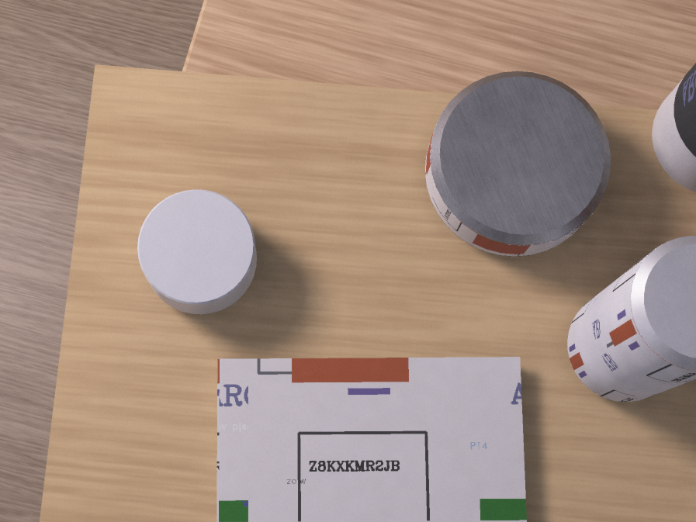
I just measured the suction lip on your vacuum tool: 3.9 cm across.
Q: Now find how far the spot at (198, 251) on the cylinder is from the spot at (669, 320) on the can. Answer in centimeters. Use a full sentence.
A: The vector from the spot at (669, 320) on the can to the spot at (198, 251) on the cylinder has a length of 22 cm.
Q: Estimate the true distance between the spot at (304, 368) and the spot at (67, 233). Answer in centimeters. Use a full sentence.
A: Going straight from the spot at (304, 368) to the spot at (67, 233) covers 84.2 cm.
